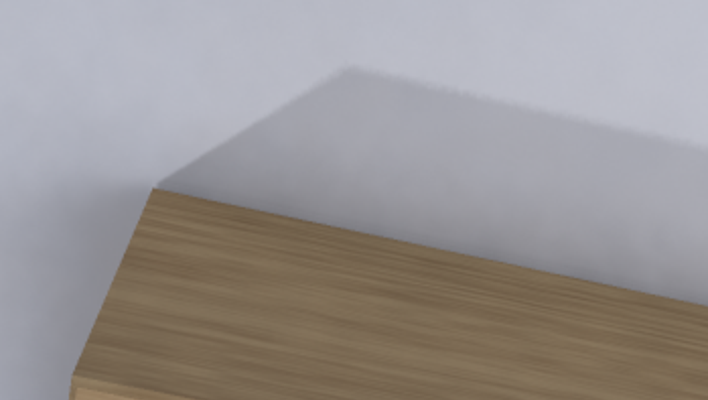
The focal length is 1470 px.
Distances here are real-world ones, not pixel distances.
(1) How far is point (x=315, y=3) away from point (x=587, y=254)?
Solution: 64 millimeters
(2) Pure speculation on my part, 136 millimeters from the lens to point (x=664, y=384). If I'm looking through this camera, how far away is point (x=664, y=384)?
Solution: 230 millimeters
